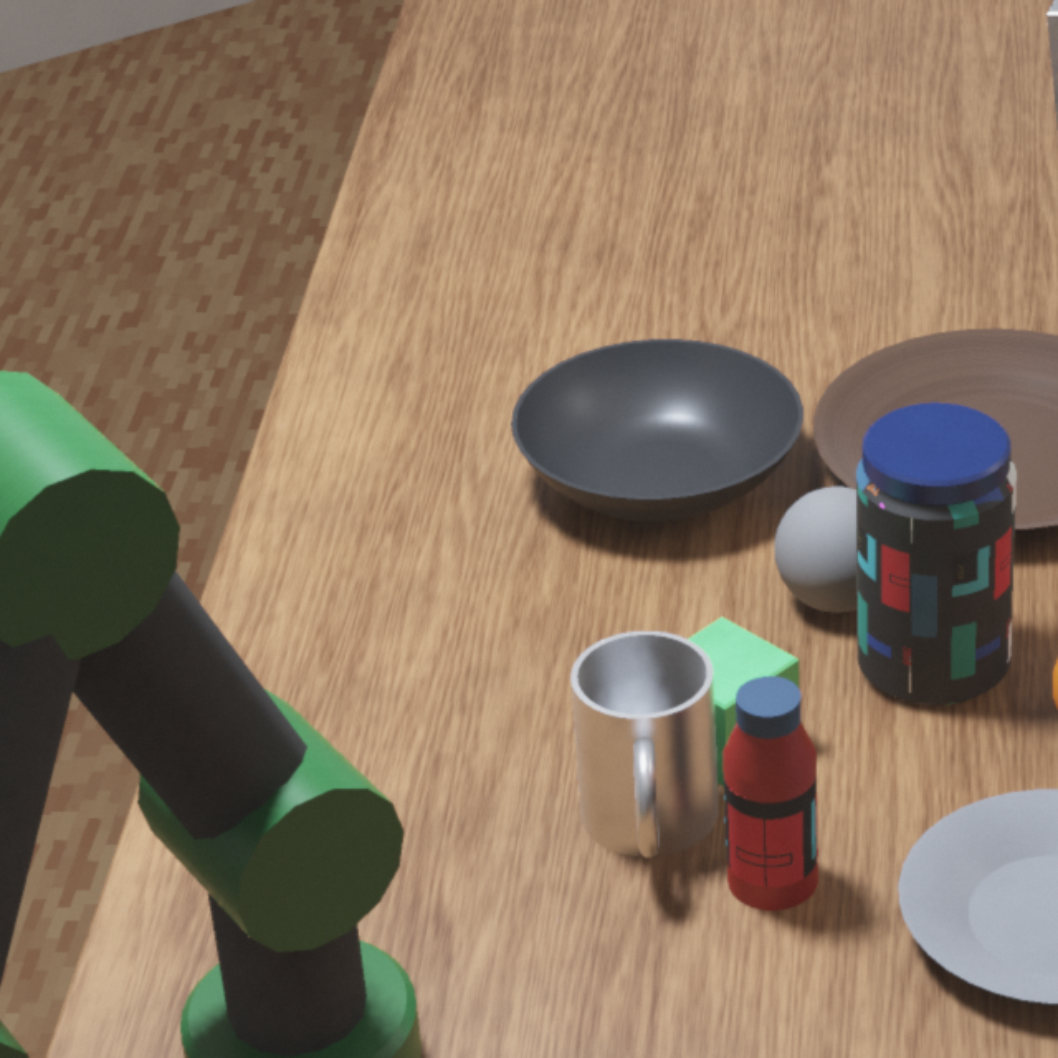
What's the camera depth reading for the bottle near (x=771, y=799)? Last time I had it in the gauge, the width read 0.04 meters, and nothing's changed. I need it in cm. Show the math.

Real size: about 4.0 cm (given)
Endpoints: (724, 794), (816, 792)
Size in pixels = sqrt((816 - 724)^2 + (794 - 792)^2) = 92 px
Focal length: about 3140 px
Distance from the camera = focal length * real size / size in pixels = 3140 * 4.0 / 92 = 136.5 cm
